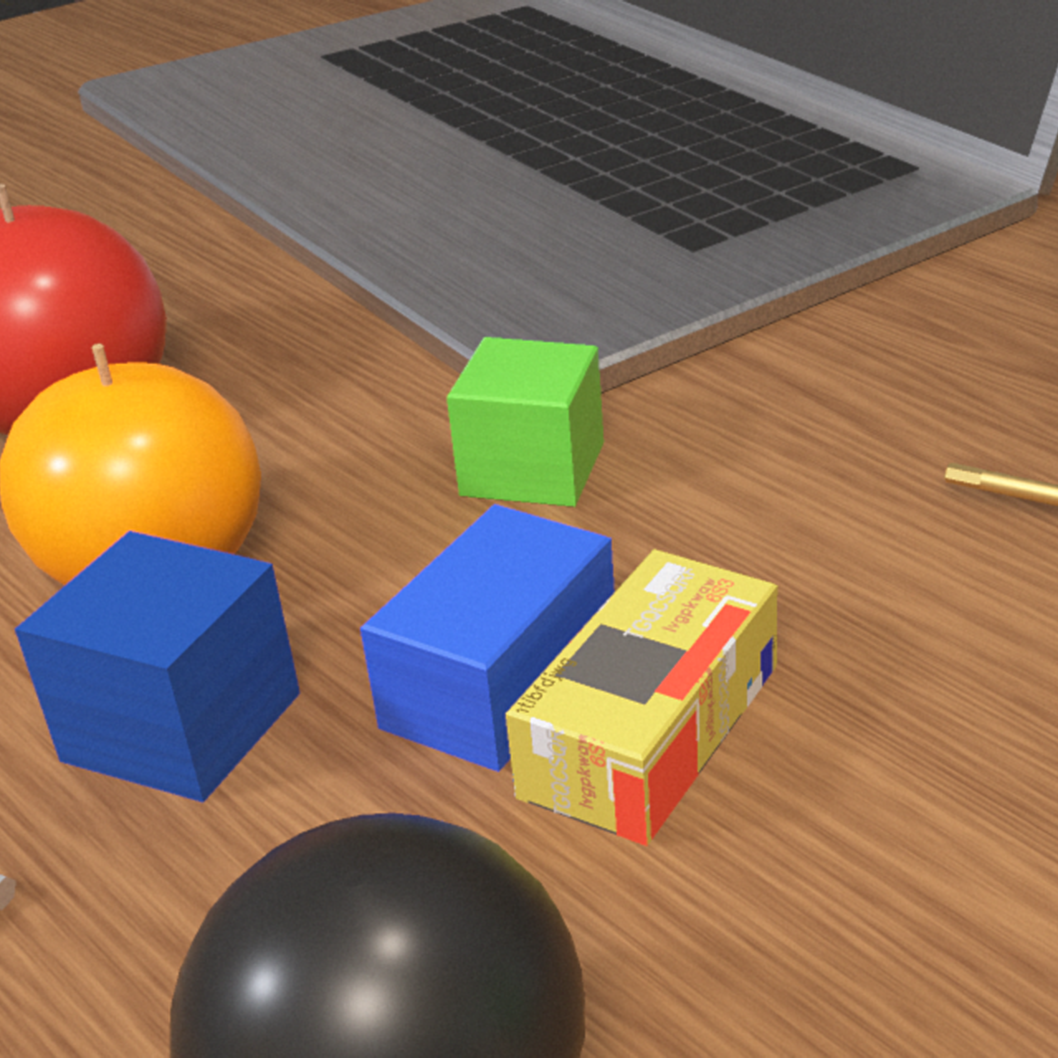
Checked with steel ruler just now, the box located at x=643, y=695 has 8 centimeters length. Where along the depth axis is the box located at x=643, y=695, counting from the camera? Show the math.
True size ≈ 8.0 cm (given)
Edges: (554, 811), (727, 570)
Apparent size = sqrt((727 - 554)^2 + (811 - 570)^2) = 297 px
Focal length ≈ 1600 px
Depth = focal length * true size / apparent size = 1600 * 8.0 / 297 = 43.1 cm
